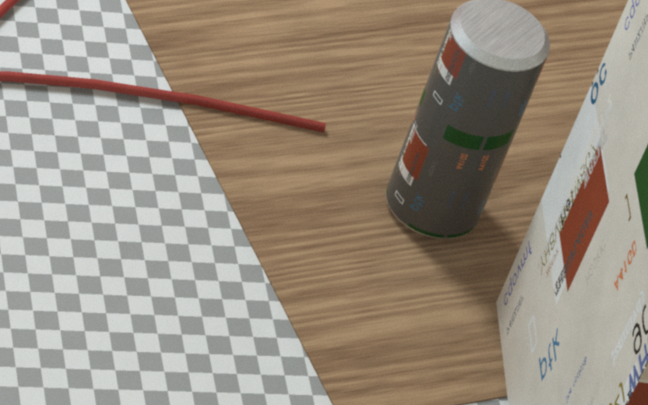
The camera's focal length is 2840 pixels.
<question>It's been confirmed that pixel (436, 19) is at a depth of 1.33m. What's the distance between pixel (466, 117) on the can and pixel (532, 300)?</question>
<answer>about 0.08m</answer>
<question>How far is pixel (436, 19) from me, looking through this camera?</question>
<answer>1.33m</answer>
